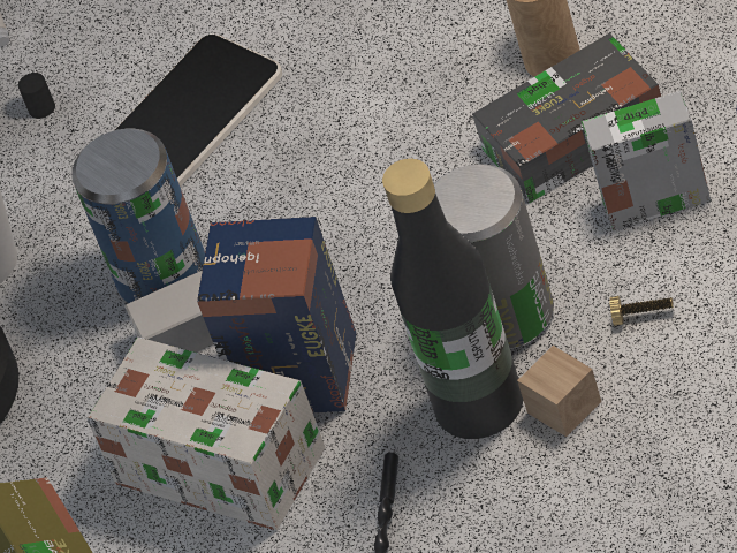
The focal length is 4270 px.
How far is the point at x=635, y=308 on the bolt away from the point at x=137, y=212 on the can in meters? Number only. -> 0.34
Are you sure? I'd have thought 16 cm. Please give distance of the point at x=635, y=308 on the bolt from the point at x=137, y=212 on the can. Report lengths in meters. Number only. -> 0.34
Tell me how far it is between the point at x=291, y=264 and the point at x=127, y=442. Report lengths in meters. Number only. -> 0.16
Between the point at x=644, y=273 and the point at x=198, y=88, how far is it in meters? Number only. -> 0.38
